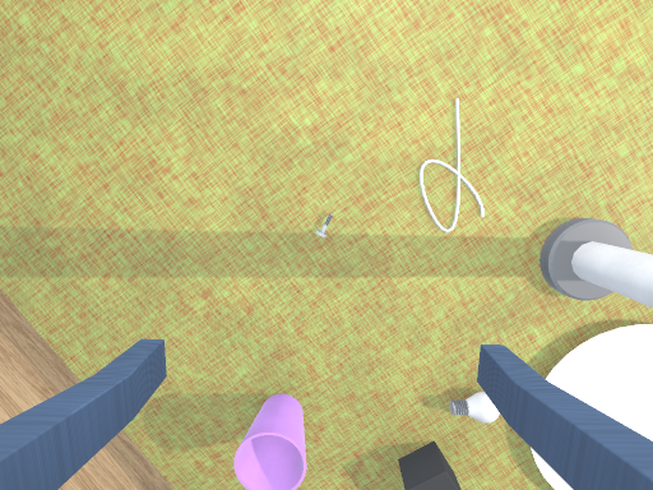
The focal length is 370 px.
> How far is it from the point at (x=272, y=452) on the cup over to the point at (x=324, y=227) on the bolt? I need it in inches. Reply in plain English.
The point at (x=272, y=452) on the cup and the point at (x=324, y=227) on the bolt are 10.4 inches apart.
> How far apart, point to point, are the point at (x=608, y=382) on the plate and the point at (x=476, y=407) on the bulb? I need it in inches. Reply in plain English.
Straight-line distance, the point at (x=608, y=382) on the plate to the point at (x=476, y=407) on the bulb: 6.5 inches.
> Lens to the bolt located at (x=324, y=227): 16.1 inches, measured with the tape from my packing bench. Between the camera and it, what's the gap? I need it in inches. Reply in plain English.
The range from the camera to the bolt located at (x=324, y=227) is 16.1 inches.
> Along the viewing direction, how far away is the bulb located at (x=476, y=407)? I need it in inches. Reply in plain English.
The bulb located at (x=476, y=407) sits 16.5 inches from the camera.
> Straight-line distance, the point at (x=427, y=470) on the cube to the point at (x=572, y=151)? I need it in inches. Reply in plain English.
The 3D distance between the point at (x=427, y=470) on the cube and the point at (x=572, y=151) comes to 15.1 inches.
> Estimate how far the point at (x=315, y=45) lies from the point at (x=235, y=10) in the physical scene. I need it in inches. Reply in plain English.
The segment joining the point at (x=235, y=10) and the point at (x=315, y=45) has a length of 3.5 inches.
